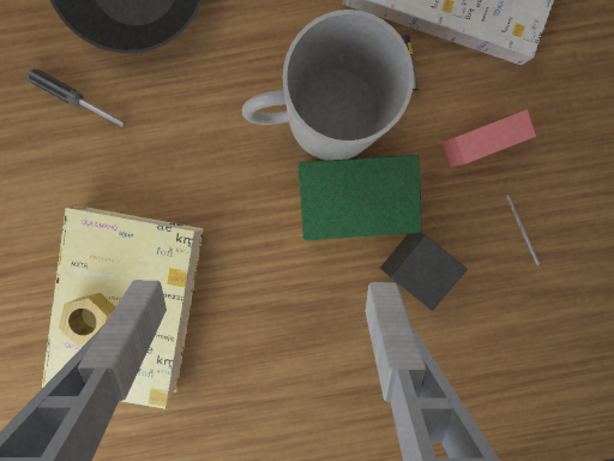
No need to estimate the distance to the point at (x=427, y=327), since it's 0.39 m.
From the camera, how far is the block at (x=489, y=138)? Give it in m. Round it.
The depth is 0.34 m.
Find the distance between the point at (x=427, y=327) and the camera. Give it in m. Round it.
Depth: 0.39 m.
